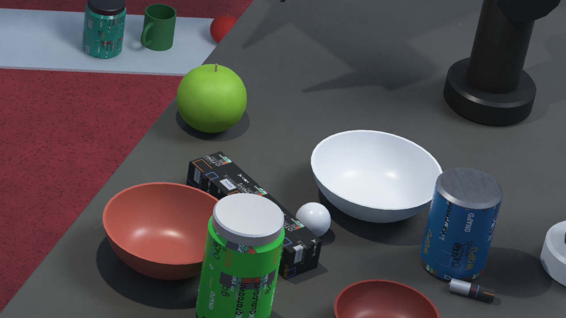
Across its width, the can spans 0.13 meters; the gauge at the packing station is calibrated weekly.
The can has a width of 0.13 meters.
